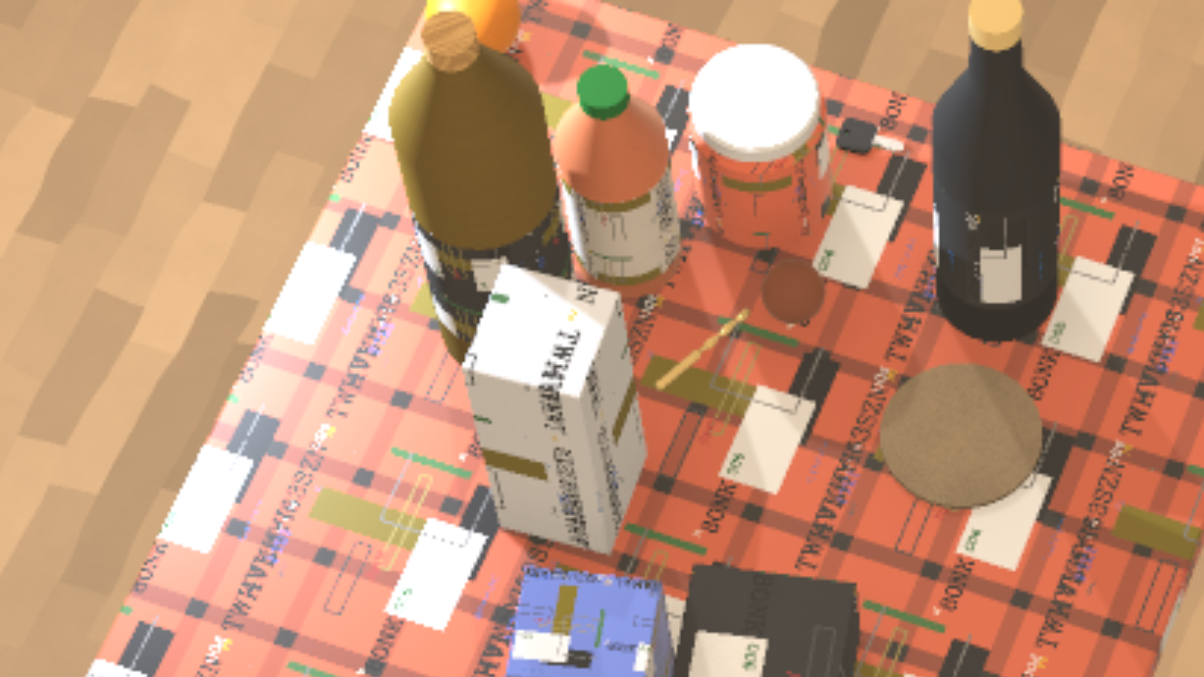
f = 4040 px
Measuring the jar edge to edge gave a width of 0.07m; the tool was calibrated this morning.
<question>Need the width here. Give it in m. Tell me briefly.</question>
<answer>0.07m wide.</answer>
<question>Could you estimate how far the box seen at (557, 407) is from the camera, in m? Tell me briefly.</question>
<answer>The depth is 1.95m.</answer>
